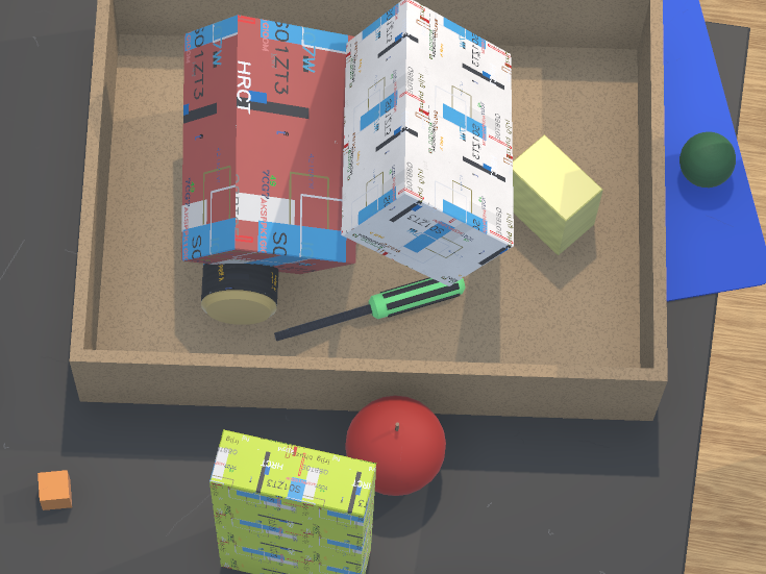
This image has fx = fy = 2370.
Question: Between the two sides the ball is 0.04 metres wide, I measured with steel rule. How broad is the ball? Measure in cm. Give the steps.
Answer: True span ≈ 4.0 cm, as given
No estimate is needed, so the answer is 4.0 cm.
